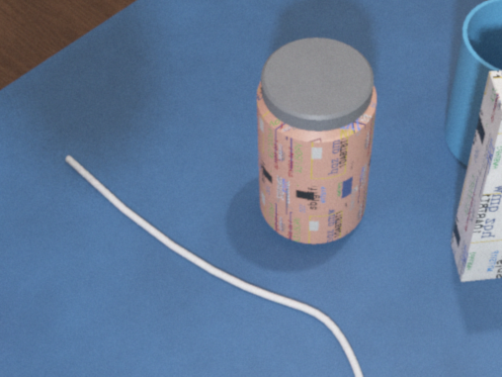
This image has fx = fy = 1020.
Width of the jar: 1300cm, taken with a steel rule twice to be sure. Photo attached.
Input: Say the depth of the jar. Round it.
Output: 65cm
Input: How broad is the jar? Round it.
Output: 1300cm can't be right. It looks like about 8cm.
